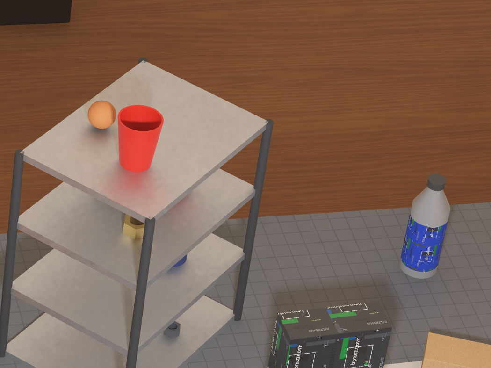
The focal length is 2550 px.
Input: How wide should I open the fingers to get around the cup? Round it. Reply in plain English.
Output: The physical width of the cup comes out to 6 centimetres.
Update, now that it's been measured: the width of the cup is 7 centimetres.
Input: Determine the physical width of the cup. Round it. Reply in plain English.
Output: The cup has a width of 7 centimetres.
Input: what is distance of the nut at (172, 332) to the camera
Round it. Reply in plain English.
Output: In camera coordinates, the nut at (172, 332) has a depth of 484 centimetres.
